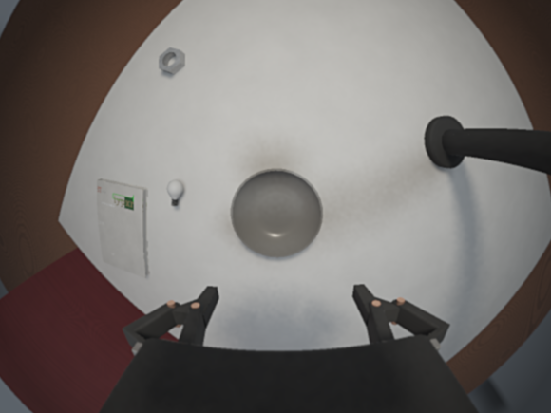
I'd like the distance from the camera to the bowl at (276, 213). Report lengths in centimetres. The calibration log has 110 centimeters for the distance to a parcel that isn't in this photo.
33.8 centimetres
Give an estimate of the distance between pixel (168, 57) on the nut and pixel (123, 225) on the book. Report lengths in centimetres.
29.9 centimetres
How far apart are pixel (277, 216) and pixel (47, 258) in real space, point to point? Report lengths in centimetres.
243 centimetres
